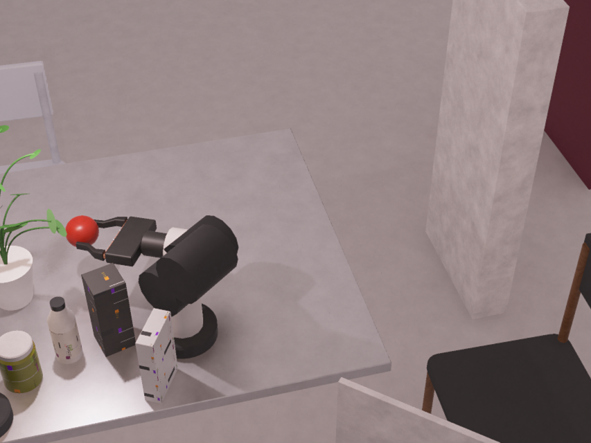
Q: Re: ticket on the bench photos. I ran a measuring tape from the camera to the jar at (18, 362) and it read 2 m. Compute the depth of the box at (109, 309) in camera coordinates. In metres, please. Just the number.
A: 2.05
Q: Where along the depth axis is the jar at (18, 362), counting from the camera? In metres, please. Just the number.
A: 2
